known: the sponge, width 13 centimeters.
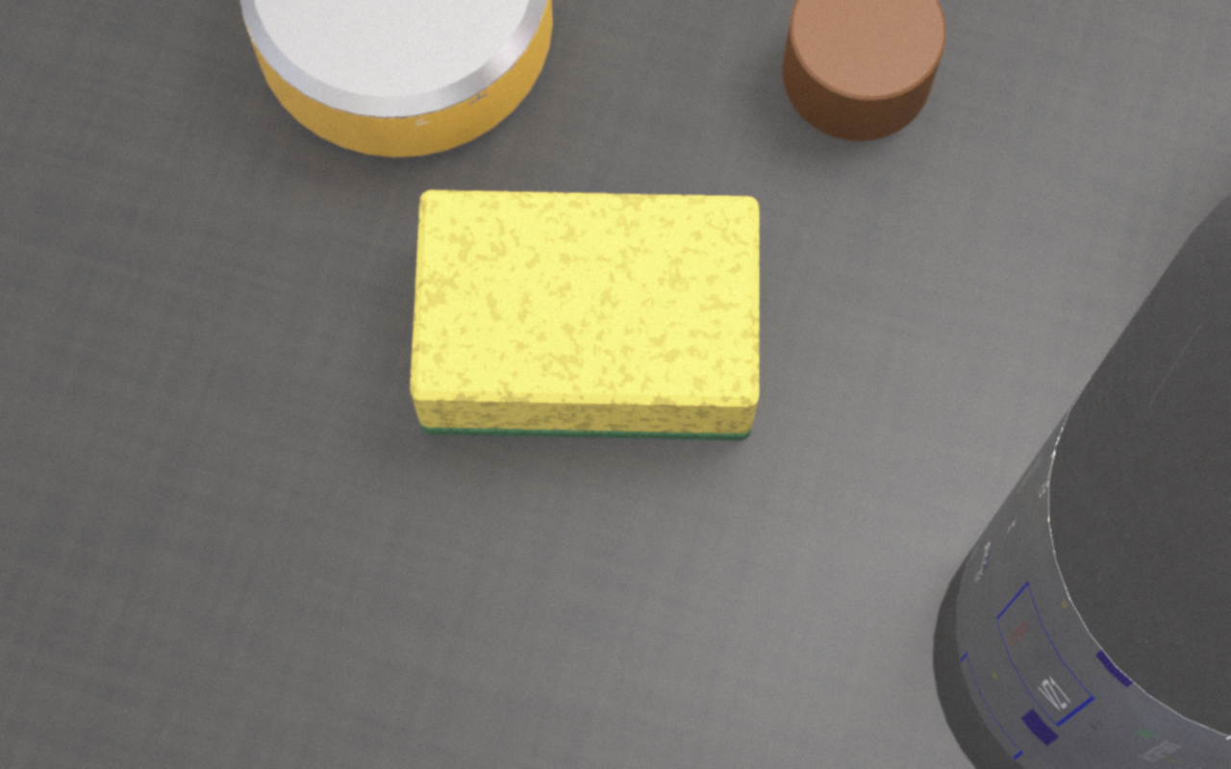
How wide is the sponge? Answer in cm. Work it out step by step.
Actual span ≈ 13.0 cm (as stated)
No estimate is needed, so the answer is 13.0 cm.
